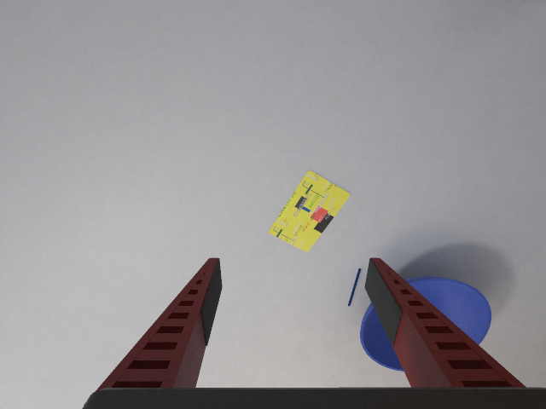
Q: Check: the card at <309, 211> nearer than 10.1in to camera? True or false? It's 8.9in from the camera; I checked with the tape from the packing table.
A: True
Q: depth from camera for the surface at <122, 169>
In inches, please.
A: 8.5in
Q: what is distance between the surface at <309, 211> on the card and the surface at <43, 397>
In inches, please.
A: 16.6in
